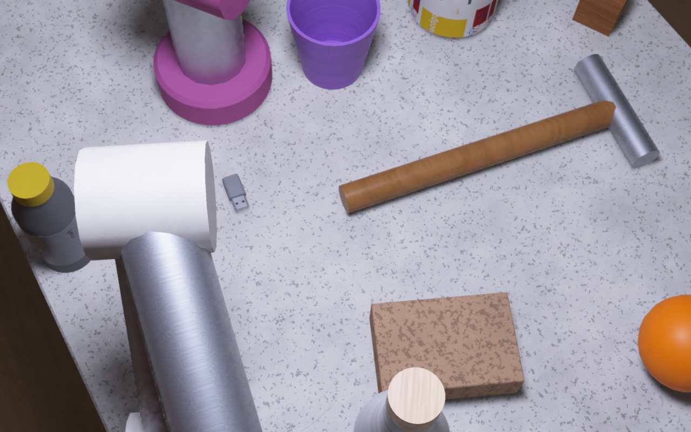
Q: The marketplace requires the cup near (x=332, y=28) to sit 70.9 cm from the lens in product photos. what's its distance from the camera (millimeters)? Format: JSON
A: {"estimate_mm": 840}
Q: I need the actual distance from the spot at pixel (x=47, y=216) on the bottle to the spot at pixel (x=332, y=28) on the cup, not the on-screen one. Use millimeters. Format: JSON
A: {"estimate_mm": 324}
